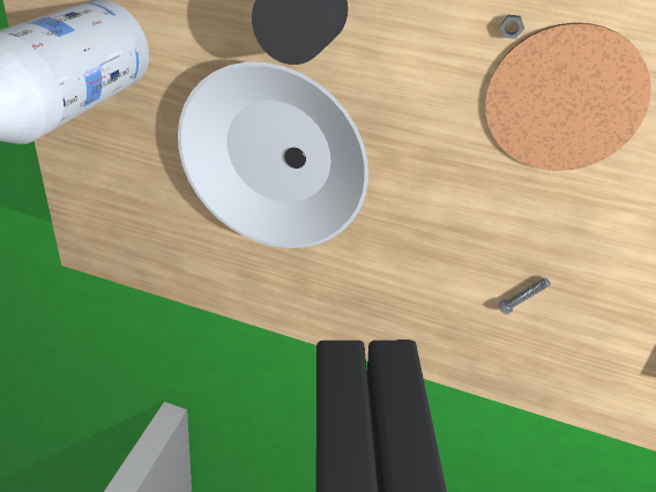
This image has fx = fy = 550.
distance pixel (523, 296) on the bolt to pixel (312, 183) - 19.8 centimetres
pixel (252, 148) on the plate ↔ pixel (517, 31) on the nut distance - 22.1 centimetres
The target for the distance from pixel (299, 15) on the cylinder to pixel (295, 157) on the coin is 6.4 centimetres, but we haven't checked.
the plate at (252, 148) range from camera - 46 centimetres
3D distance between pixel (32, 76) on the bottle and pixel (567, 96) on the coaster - 34.3 centimetres
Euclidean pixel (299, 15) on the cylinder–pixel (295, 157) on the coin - 13 centimetres
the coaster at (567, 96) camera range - 36.6 centimetres
